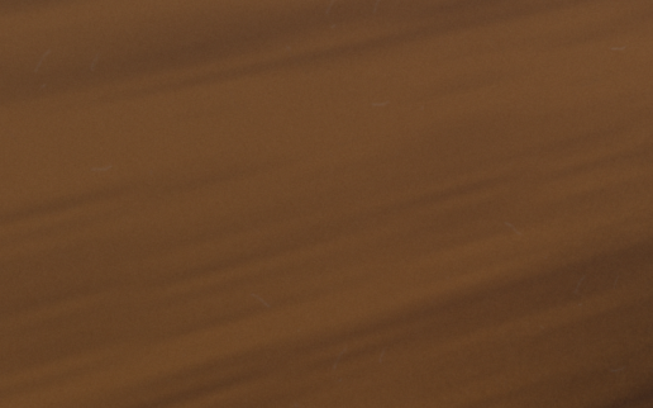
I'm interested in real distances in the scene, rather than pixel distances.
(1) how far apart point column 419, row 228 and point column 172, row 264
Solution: Around 2 in
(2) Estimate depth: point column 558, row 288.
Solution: Around 20.7 in
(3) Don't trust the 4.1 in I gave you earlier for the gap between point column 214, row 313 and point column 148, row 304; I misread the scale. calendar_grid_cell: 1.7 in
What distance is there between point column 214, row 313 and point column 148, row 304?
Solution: Around 0.5 in
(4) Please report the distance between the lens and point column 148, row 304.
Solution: Around 18.2 in
